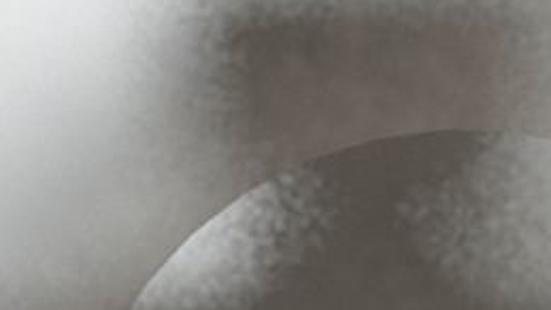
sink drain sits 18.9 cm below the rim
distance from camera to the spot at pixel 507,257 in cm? 13.4 cm.
